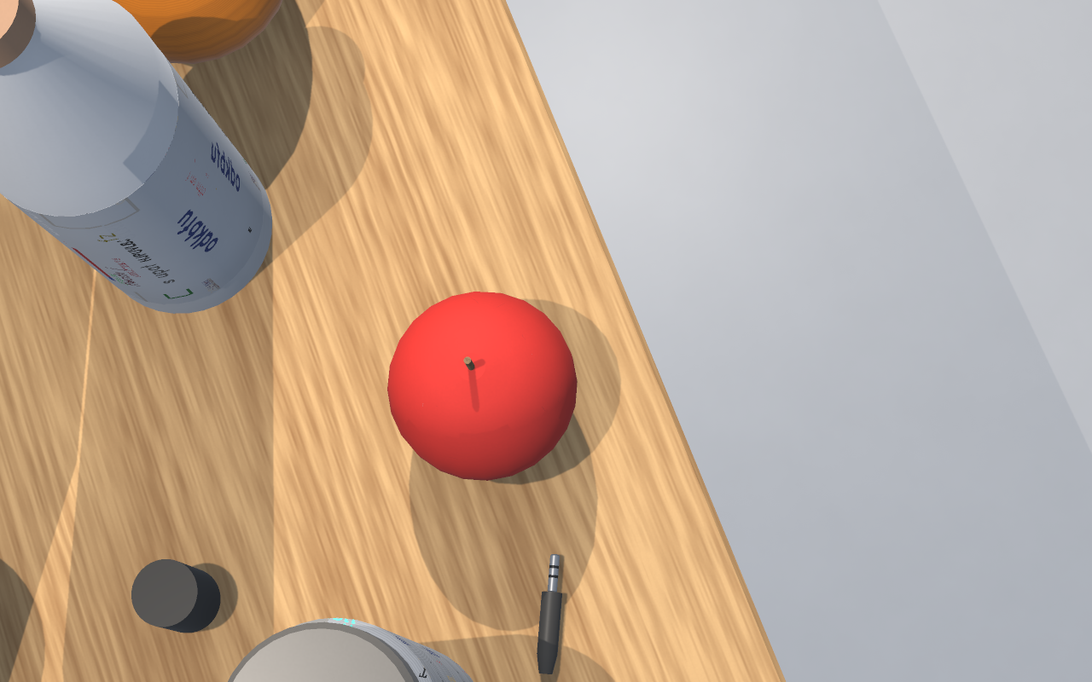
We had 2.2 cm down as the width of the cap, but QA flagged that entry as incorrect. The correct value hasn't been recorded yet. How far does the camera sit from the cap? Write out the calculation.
Actual span: about 2.3 cm
Edges: (165, 627), (186, 564)
Apparent span = sqrt((186 - 165)^2 + (627 - 564)^2) = 66 px
Focal length: about 1770 px
Distance from the camera = focal length * actual span / apparent span = 1770 * 2.3 / 66 = 61.7 cm
